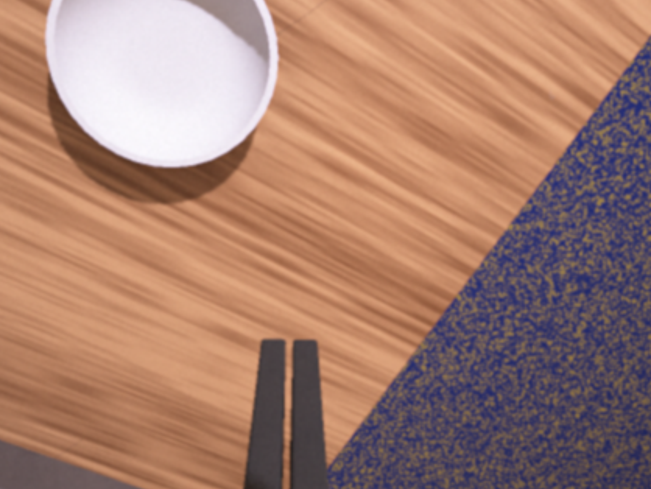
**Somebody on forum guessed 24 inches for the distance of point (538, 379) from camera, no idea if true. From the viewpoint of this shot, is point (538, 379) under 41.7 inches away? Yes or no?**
no

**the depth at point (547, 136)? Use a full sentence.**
Point (547, 136) sits 11 inches from the camera.

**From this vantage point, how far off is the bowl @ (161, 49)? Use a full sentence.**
The distance between the lens and the bowl @ (161, 49) is 9.2 inches.

